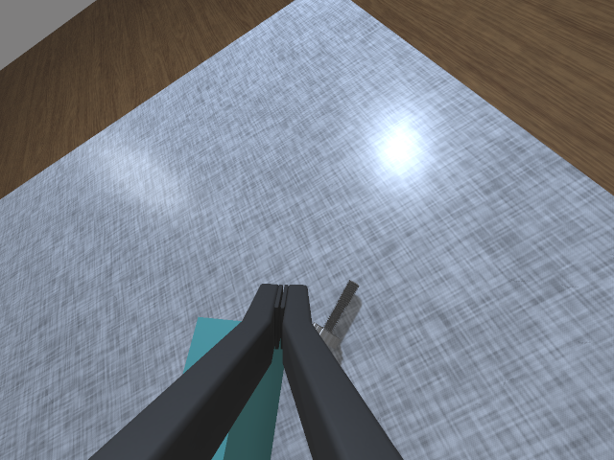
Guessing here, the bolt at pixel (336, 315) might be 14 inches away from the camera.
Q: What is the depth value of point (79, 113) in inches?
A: 86
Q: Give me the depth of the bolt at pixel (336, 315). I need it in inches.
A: 9.1
